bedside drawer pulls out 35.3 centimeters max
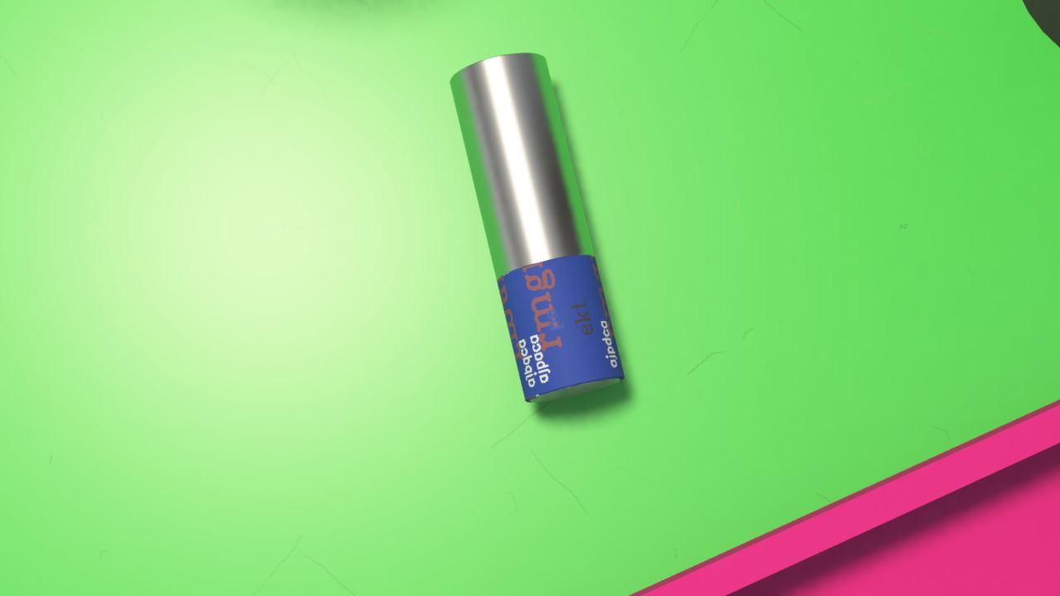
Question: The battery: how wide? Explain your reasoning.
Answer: Depth ≈ 33.9 cm
Edges: (487, 237), (584, 214)
Apparent size = √((584 - 487)² + (237 - 214)²) = 100 px
Focal length ≈ 1660 px
Real size = depth × apparent size / focal length = 33.9 × 100 / 1660 = 2.0 cm
